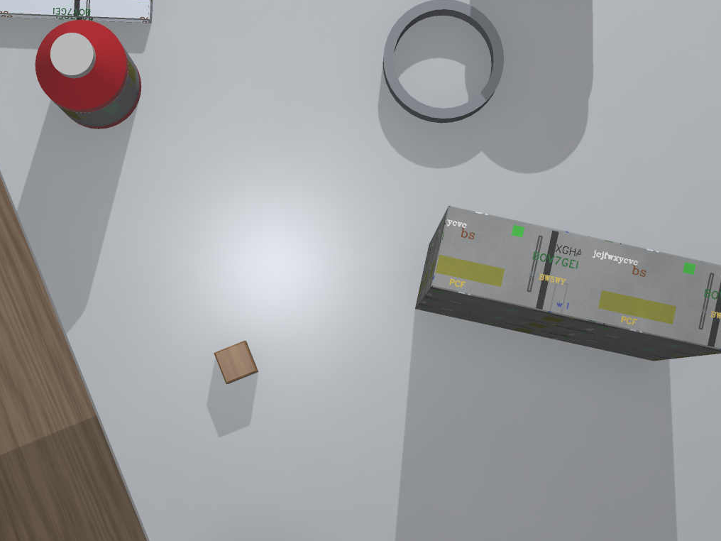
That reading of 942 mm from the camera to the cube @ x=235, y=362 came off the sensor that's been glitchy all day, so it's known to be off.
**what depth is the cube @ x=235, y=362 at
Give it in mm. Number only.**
1444

